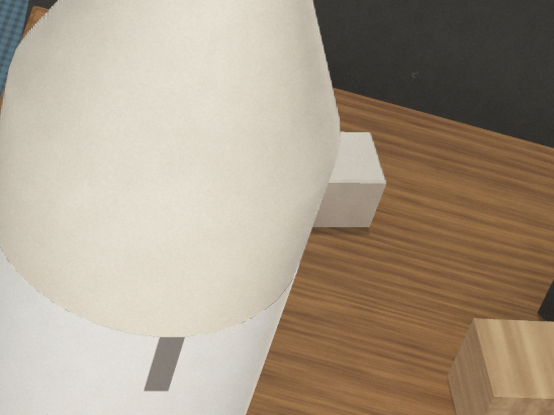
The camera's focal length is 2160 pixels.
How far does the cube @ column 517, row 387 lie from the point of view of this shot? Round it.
66 cm.
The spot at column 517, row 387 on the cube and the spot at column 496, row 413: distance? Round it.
1 cm.
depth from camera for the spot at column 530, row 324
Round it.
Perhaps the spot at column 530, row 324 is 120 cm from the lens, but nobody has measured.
68 cm.
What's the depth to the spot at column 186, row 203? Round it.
45 cm.
